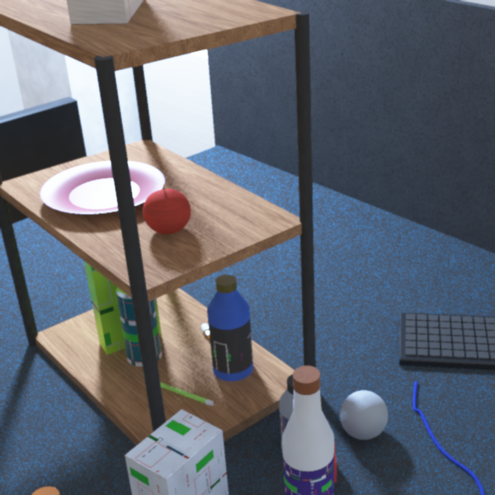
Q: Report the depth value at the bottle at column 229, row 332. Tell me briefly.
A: It's about 1141mm away.
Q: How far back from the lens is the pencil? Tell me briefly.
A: 1152mm.
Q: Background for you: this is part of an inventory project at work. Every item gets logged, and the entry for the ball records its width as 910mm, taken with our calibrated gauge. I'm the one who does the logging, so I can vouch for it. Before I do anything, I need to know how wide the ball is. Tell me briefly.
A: 910mm can't be right. It looks like about 64mm.
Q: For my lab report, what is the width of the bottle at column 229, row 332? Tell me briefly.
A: Close to 60mm.
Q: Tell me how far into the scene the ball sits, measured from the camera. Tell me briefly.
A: It's 1063mm away.
